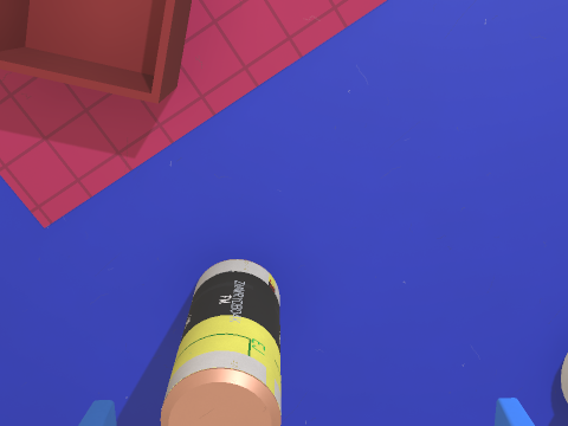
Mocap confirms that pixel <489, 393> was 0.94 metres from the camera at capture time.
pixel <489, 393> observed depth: 0.94 metres
